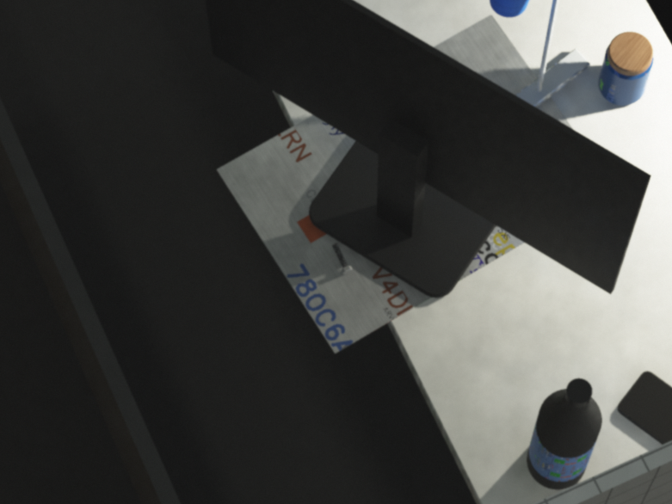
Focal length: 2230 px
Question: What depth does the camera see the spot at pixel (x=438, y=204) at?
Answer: 9.6 ft

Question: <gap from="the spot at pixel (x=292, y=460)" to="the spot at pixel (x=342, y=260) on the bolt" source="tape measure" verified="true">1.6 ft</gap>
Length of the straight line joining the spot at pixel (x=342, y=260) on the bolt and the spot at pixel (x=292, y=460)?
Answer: 1.6 ft

